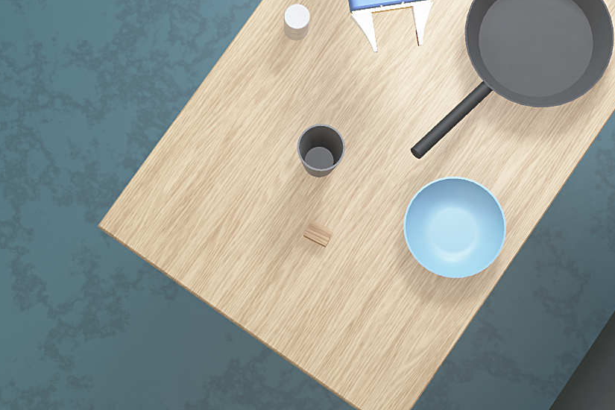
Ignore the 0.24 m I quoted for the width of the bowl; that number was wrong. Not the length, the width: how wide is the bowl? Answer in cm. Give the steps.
Depth ~ 305.8 cm
Endpoints: (409, 204), (500, 250)
Size in pixels = sqrt((500 - 409)**2 + (250 - 204)**2) = 102 px
Focal length ~ 1930 px
True size = depth * size in pixels / focal length = 305.8 * 102 / 1930 = 16.2 cm
